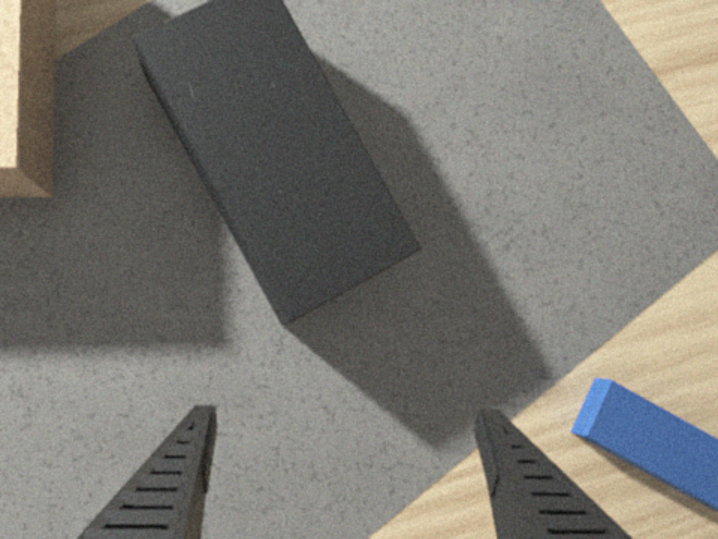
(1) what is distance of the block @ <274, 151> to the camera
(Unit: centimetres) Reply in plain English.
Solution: Its depth is about 24.5 centimeters.
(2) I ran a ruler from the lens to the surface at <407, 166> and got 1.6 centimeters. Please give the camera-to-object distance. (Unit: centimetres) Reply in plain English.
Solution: Roughly 29.2 centimeters. The 1.6 centimeters figure must have the wrong number or unit.
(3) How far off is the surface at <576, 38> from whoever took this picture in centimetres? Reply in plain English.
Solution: Close to 31.3 centimeters.
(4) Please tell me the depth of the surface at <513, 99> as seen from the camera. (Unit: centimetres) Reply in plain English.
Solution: About 30.4 centimeters from the camera.
